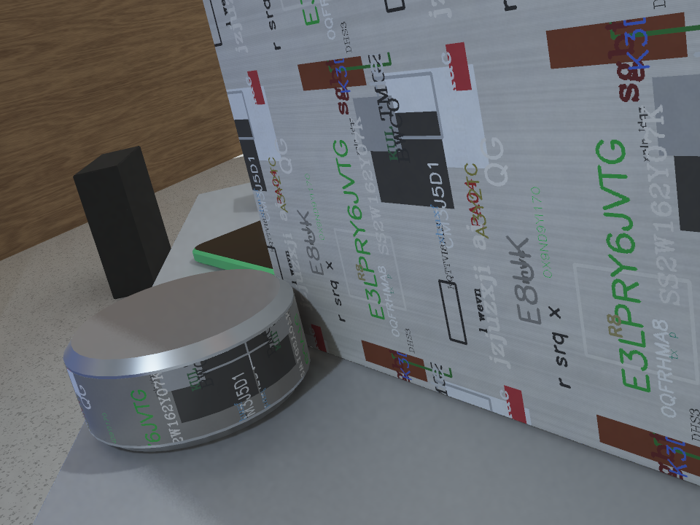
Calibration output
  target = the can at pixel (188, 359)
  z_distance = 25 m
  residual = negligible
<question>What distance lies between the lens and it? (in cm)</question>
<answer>It looks closer to 24.8cm, so I'd double-check that 25 m.</answer>
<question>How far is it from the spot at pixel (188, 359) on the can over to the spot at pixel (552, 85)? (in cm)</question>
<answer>13.9cm.</answer>
